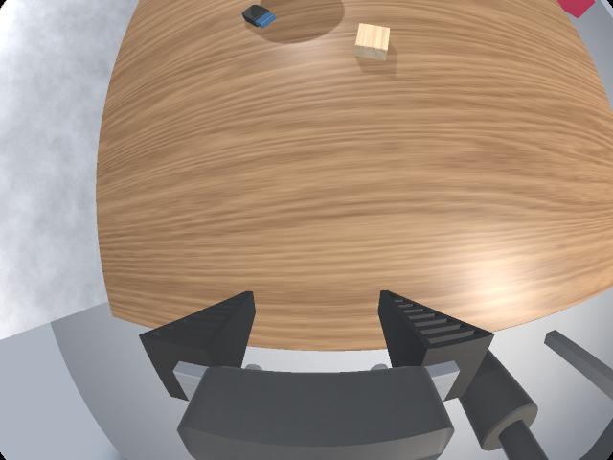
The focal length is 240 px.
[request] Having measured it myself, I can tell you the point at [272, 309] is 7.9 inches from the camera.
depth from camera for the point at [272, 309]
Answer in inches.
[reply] 7.9
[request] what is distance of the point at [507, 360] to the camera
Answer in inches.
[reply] 33.9
